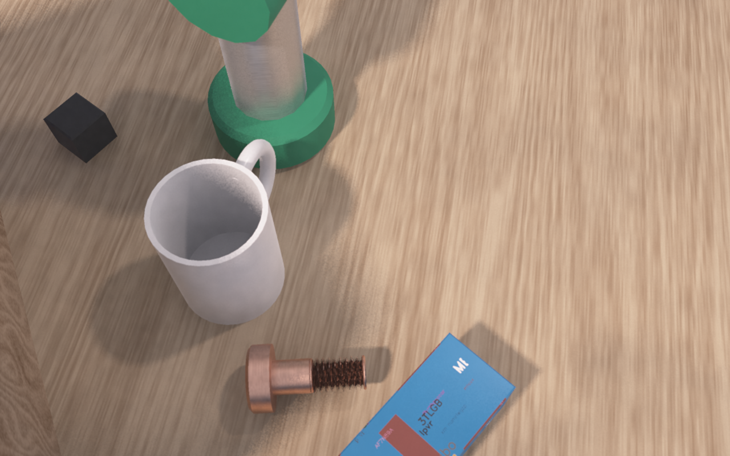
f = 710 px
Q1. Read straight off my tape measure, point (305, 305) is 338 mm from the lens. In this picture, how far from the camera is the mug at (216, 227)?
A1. 346 mm

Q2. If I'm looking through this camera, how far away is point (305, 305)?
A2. 338 mm

